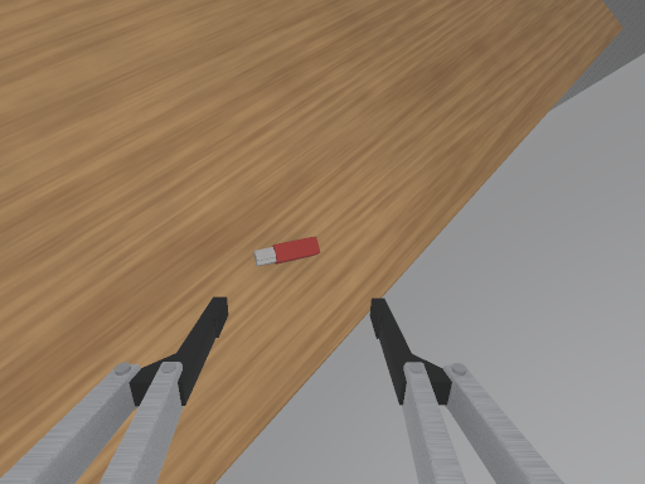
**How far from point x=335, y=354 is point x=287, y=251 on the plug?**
0.223 meters

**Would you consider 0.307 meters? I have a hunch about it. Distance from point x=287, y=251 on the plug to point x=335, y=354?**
0.223 meters

